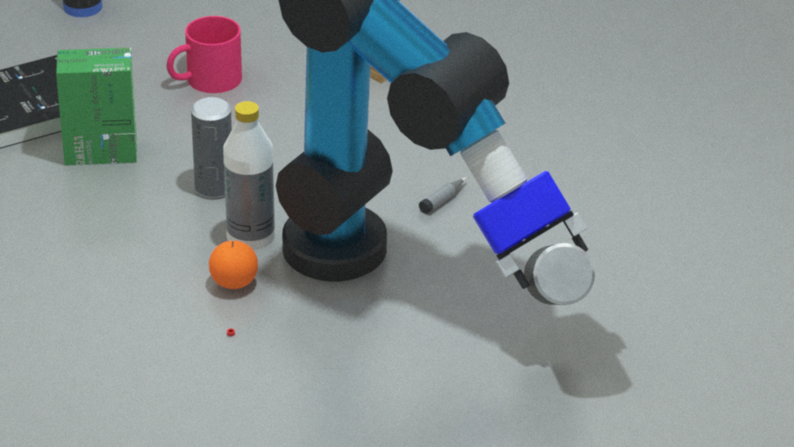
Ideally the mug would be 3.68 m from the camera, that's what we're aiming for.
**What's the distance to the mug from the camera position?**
~3.3 m

